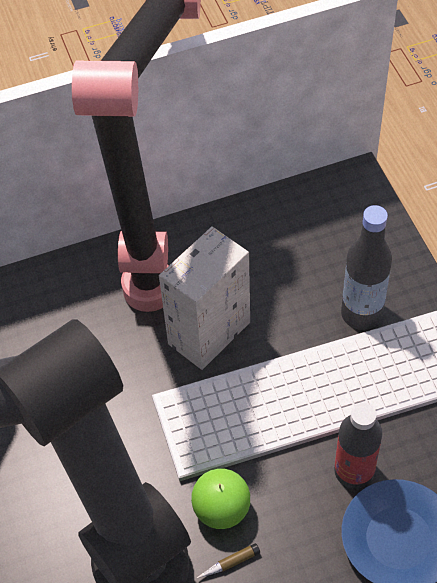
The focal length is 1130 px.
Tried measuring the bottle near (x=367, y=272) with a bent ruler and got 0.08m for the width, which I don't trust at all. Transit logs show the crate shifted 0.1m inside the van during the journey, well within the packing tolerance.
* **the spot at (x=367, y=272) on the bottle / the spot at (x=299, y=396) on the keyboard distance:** 0.19m
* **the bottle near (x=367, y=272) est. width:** 0.06m
